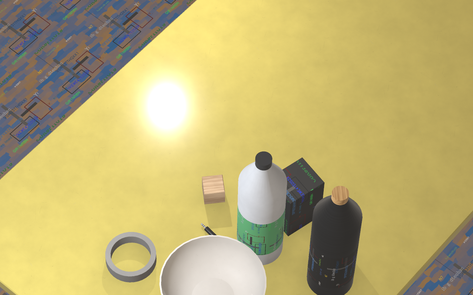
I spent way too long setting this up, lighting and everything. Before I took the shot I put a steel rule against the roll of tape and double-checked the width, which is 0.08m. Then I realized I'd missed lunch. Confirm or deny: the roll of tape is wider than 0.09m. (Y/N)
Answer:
N
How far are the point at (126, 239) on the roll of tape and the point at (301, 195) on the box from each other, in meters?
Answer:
0.29m
